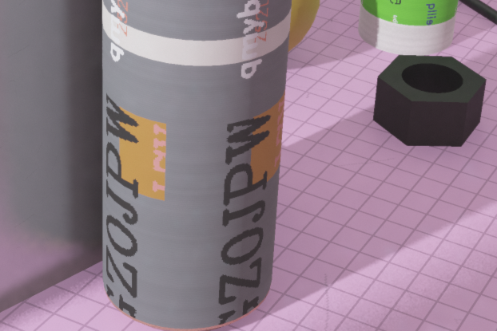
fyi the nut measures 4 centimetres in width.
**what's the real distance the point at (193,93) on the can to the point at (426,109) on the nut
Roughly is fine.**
approx. 15 centimetres

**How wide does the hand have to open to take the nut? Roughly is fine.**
4 centimetres

